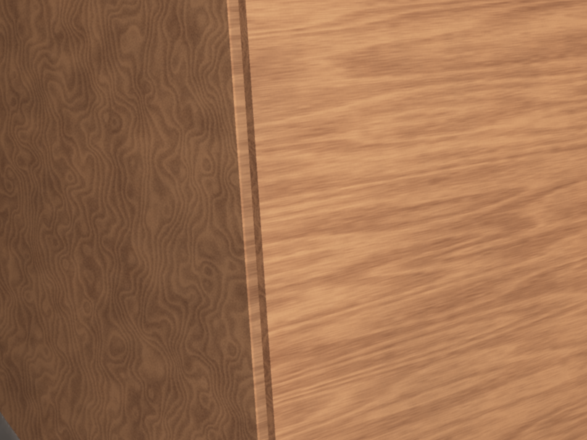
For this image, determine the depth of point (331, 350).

Roughly 48.1 cm from the viewpoint.

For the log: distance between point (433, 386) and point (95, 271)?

Just about 13.3 cm.

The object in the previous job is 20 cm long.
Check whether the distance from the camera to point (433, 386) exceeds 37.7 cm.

Yes.

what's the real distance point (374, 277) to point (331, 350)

Somewhere around 3.2 cm.

